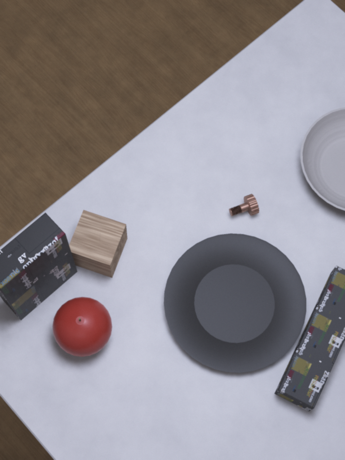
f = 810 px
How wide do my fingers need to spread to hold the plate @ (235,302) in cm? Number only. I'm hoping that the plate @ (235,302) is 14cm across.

19

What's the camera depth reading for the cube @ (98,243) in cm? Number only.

106

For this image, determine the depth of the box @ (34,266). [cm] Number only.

96.2

